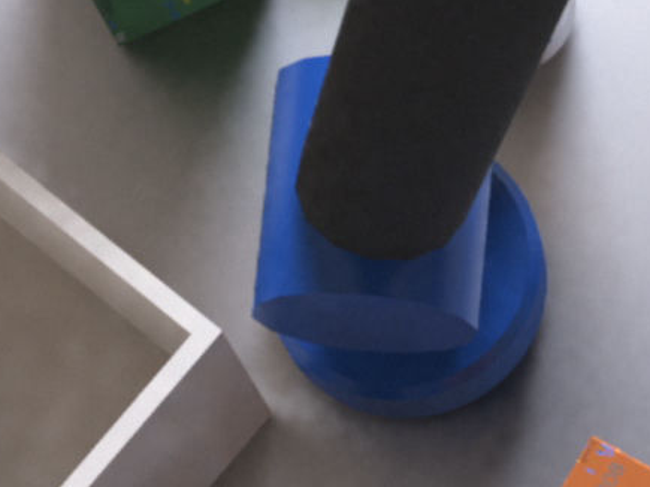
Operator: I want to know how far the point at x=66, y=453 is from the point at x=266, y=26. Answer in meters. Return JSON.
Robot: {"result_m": 0.18}
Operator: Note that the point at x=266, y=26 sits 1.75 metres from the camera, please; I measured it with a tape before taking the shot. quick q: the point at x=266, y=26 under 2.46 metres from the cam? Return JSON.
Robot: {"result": true}
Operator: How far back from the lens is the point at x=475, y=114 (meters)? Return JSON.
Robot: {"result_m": 1.37}
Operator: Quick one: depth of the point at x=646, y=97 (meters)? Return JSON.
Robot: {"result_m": 1.72}
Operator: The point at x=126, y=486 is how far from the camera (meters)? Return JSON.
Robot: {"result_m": 1.61}
